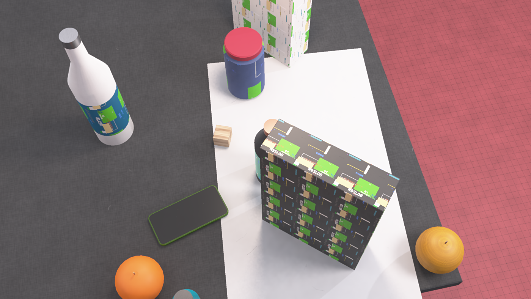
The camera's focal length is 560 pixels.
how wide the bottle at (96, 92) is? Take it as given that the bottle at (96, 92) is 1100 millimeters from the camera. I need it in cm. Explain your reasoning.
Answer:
Depth = 110.0 cm (from the question)
Endpoints: (74, 95), (112, 76)
Size in the image = sqrt((112 - 74)^2 + (95 - 76)^2) = 42 px
Physical size = depth * size in the image / focal length = 110.0 * 42 / 560 = 8.2 cm
